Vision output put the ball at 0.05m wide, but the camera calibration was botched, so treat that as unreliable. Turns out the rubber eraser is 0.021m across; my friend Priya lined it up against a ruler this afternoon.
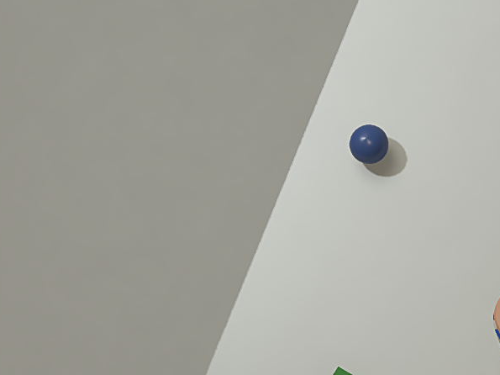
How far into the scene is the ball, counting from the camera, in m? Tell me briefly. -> I'd say 3.5m.
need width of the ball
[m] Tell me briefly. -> I'd say 0.04m.
